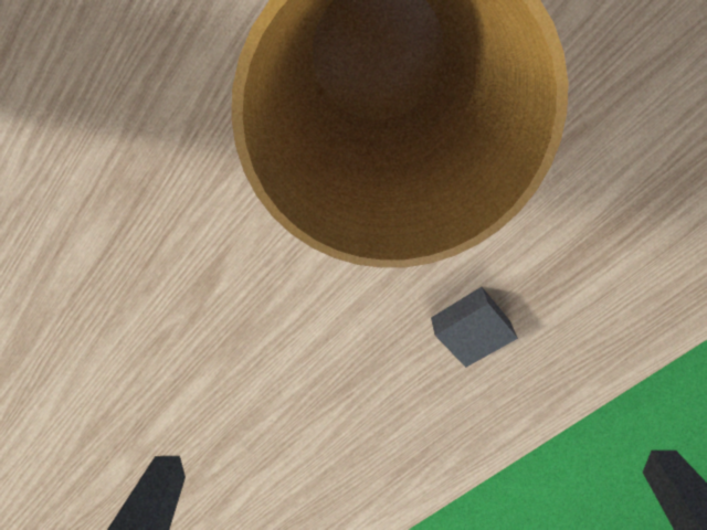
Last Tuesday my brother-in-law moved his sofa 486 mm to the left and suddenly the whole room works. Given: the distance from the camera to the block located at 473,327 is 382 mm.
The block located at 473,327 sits 382 mm from the camera.
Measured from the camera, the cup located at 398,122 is 307 mm away.
